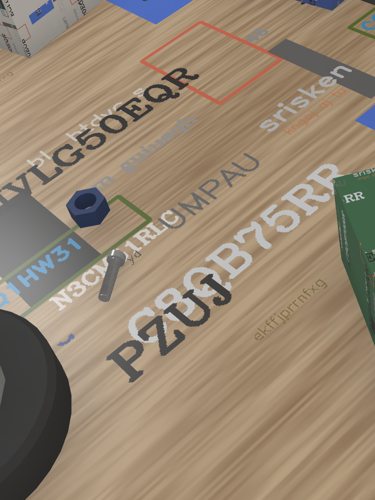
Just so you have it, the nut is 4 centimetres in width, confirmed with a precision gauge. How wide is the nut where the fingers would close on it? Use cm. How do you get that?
True size ~ 4.0 cm (as stated)
No estimate is needed, so the answer is 4.0 cm.
